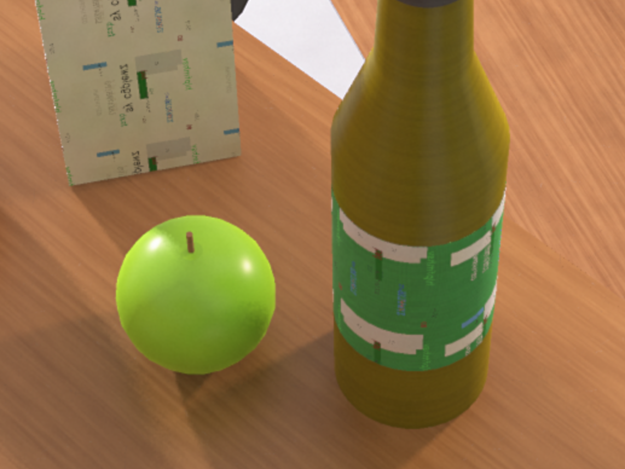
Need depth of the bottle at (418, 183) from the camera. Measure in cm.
64.9 cm
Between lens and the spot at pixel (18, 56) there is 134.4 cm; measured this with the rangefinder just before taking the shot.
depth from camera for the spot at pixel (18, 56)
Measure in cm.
134.4 cm
